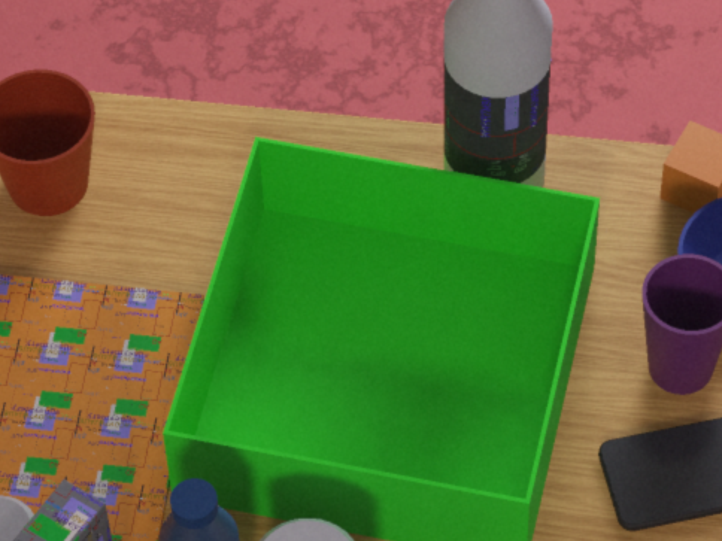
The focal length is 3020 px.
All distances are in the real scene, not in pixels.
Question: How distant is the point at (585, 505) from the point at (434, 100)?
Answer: 1.35 metres

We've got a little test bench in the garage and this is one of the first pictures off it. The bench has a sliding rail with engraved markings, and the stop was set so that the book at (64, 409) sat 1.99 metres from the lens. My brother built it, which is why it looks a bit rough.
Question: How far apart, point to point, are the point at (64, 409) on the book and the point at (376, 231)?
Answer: 0.25 metres

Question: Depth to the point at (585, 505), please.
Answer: 1.95 metres

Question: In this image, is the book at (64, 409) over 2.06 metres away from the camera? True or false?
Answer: false

